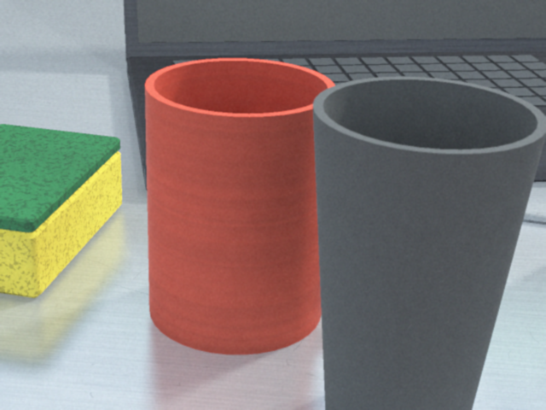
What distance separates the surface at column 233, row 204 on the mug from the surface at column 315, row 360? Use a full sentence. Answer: Measured in 3D, the distance from the surface at column 233, row 204 on the mug to the surface at column 315, row 360 is 6.9cm.
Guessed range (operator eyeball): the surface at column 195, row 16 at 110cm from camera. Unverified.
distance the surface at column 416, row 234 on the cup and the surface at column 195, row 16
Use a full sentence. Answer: Going straight from the surface at column 416, row 234 on the cup to the surface at column 195, row 16 covers 45.1cm.
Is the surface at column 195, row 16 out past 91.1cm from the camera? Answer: No
